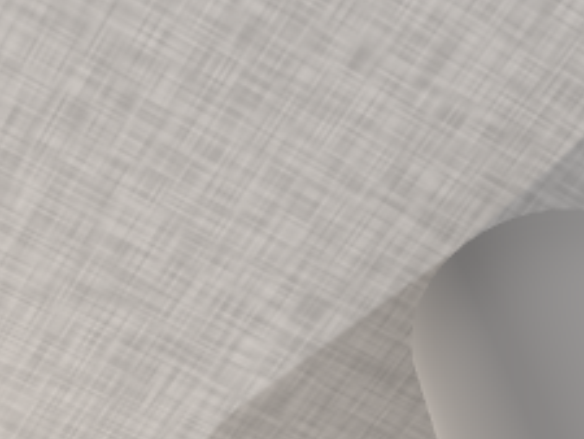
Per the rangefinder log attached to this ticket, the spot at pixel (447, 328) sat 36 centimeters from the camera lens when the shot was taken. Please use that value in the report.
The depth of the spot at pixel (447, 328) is 36 centimeters.
